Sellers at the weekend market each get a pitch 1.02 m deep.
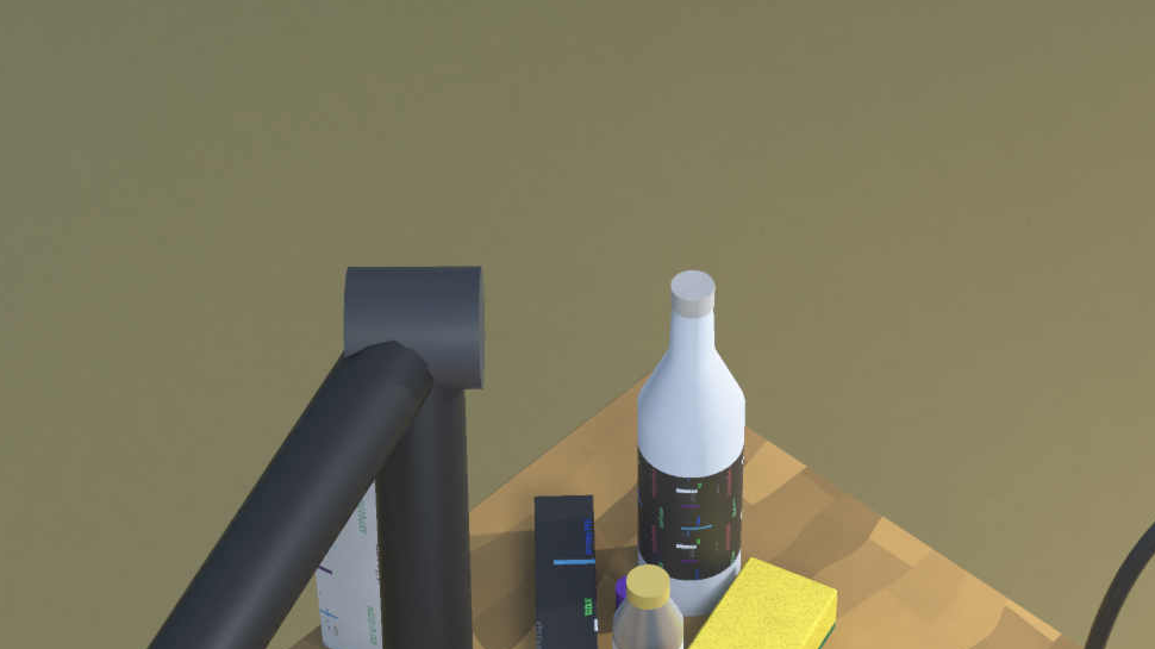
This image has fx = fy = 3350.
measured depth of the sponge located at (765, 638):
2.4 m
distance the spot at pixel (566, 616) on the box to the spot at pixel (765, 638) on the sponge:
0.15 m
